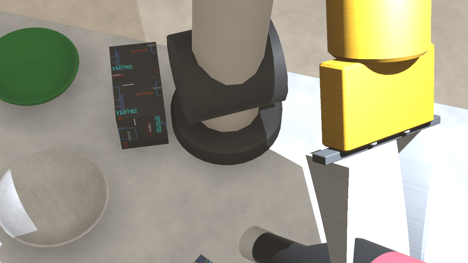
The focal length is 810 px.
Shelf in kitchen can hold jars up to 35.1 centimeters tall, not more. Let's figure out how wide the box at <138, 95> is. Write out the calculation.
Depth ≈ 99.1 cm
Opposite edges: (114, 98), (162, 92)
Size in pixels = sqrt((162 - 114)^2 + (98 - 92)^2) = 48 px
Real size = depth * size in pixels / focal length = 99.1 * 48 / 810 = 5.9 cm
